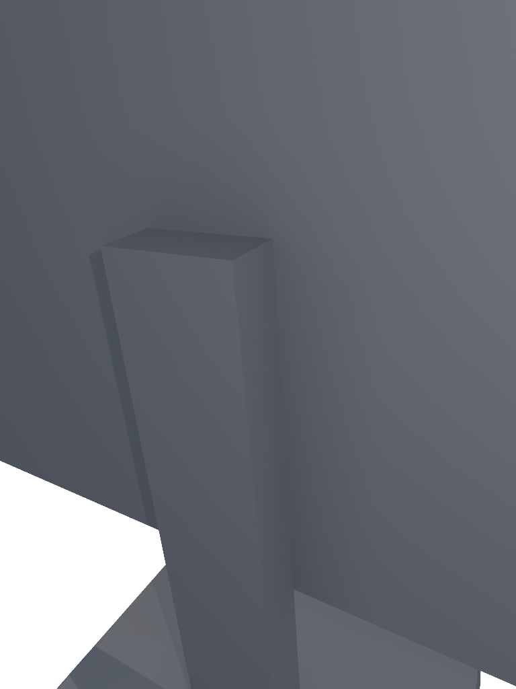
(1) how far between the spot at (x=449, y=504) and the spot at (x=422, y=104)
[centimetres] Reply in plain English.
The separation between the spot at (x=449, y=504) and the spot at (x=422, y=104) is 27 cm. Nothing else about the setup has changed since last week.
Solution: The answer is 27 cm.
